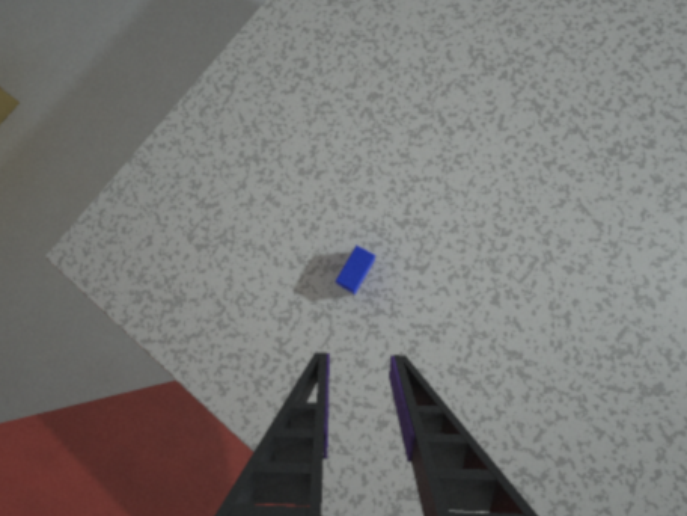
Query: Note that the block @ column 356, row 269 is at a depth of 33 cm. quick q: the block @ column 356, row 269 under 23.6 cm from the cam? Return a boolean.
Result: false
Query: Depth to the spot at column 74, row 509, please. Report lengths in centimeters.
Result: The camera is 46.3 cm from the spot at column 74, row 509.
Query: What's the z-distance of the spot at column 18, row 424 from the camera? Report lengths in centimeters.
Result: The camera is 51.3 cm from the spot at column 18, row 424.
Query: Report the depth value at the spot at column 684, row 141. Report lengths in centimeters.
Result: The depth is 36.3 cm.
